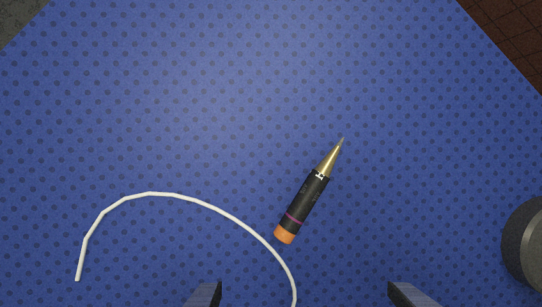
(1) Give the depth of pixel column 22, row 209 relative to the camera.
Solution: 8 inches
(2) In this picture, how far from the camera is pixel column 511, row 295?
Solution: 9.4 inches
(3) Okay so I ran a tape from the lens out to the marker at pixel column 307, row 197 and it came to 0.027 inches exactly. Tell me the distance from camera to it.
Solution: It looks closer to 8 inches, so I'd double-check that 0.027 inches.
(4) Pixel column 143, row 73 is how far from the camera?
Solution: 8.1 inches
